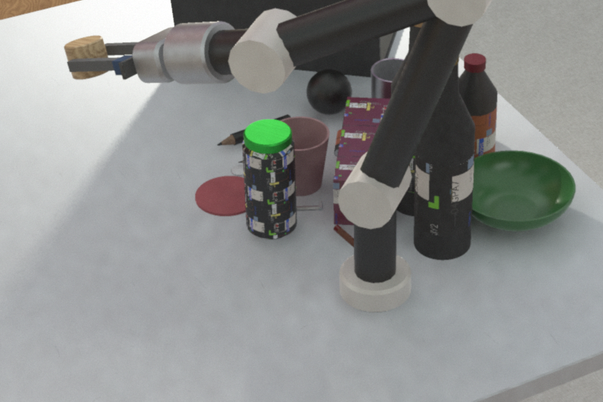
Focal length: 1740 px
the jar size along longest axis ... 0.16m
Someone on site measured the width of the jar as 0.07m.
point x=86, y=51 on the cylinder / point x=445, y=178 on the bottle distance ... 0.5m
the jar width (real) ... 0.07m
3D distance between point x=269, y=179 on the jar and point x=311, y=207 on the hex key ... 0.14m
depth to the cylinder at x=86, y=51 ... 2.24m
